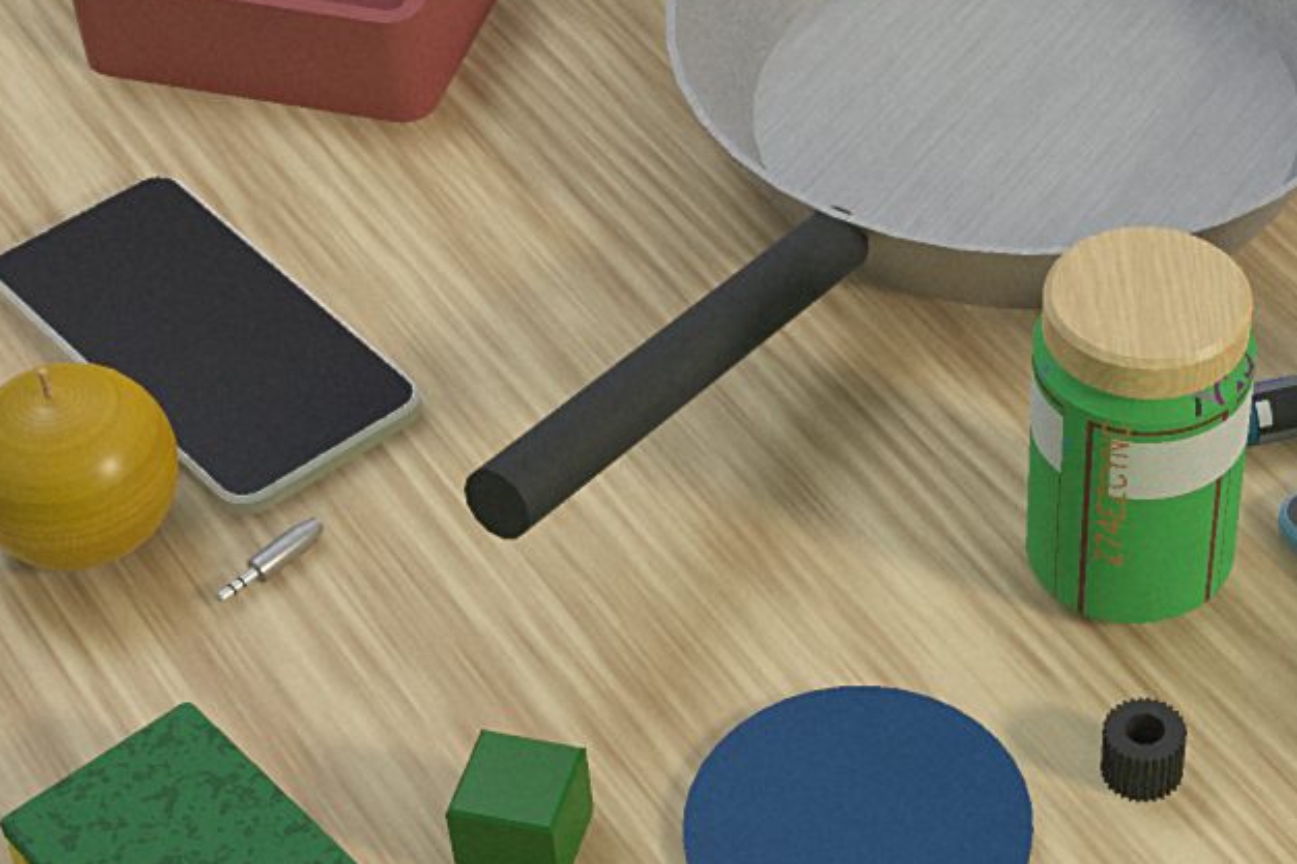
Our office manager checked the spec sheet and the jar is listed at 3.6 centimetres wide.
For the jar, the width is 3.6 centimetres.
